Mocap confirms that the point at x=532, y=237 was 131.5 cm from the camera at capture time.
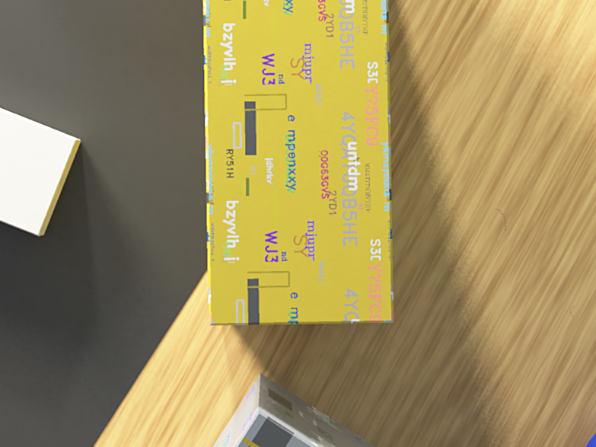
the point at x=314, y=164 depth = 110.9 cm
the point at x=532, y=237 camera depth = 131.5 cm
